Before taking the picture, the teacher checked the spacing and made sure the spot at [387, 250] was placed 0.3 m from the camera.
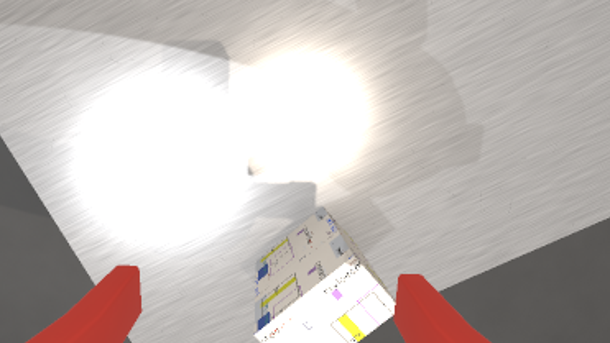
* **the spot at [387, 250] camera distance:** 0.3 m
